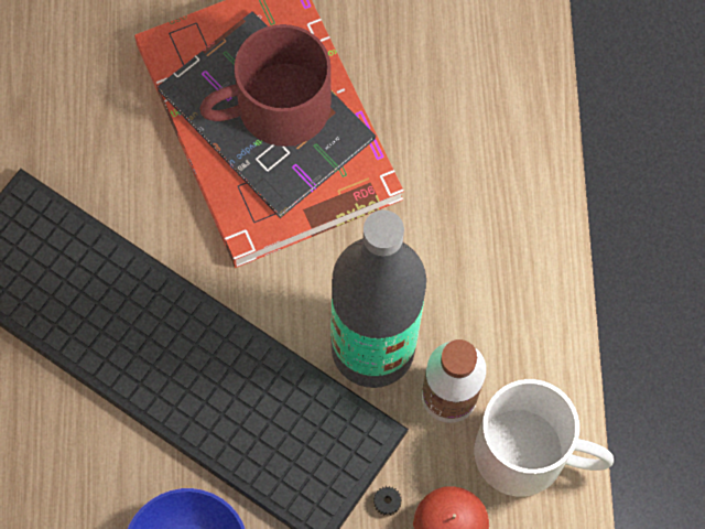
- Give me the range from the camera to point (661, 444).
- I'd say 7.5 ft.
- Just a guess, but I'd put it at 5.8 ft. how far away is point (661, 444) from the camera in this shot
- 7.5 ft, roughly.
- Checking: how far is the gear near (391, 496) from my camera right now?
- Around 4.8 ft.
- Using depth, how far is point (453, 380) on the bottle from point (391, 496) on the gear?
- My estimate is 0.4 ft.
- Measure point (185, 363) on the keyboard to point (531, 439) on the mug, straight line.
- roughly 1 ft
